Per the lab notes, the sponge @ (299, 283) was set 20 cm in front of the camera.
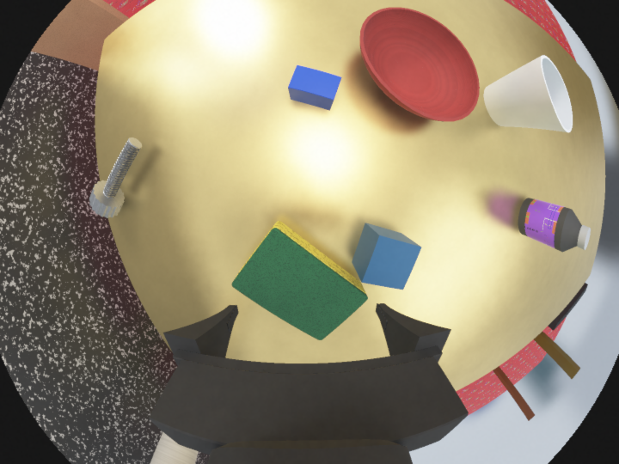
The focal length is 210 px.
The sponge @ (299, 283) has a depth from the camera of 20 cm.
